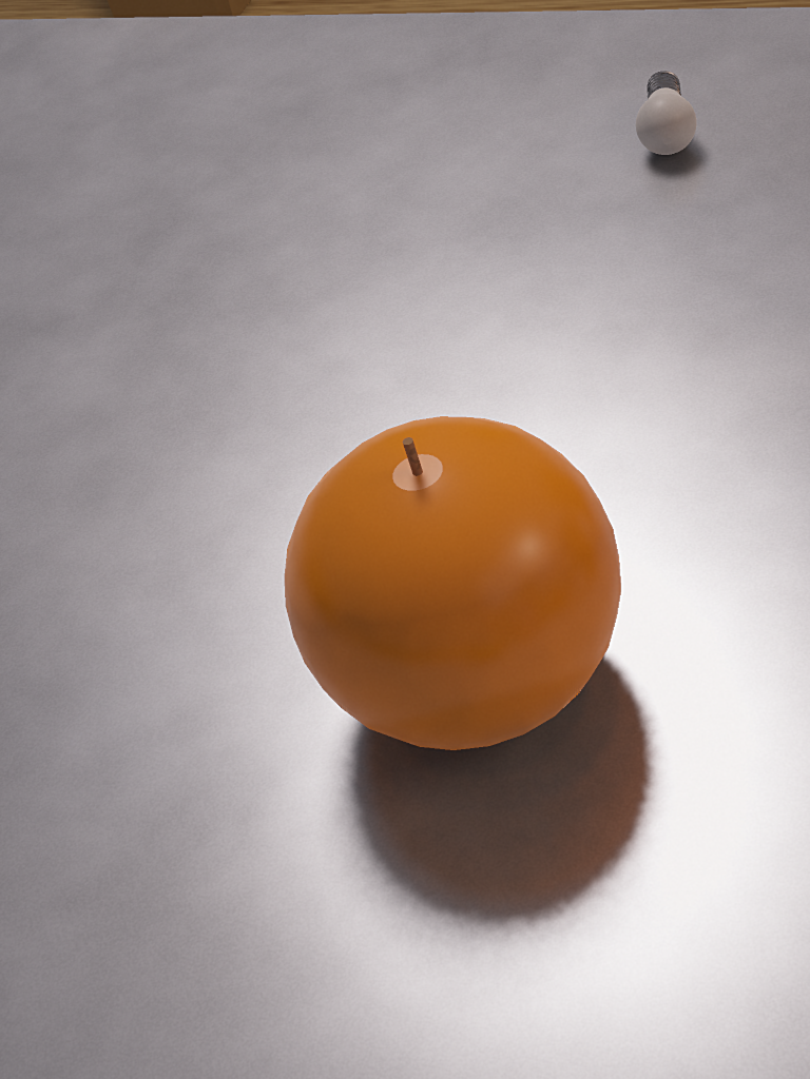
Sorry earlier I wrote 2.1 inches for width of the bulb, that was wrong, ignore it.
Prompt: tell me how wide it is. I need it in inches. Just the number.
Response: 0.8

